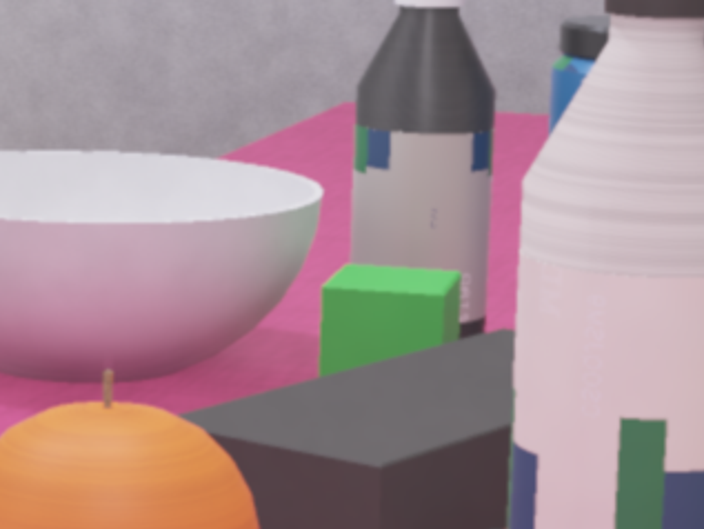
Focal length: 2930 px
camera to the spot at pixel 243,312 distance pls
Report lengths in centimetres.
~117.1cm

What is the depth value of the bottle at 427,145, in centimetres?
~124cm

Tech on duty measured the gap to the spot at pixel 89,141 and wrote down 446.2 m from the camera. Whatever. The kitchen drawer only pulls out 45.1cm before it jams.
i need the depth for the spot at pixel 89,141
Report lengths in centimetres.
446.2 m can't be right. It looks like about 446.2cm.

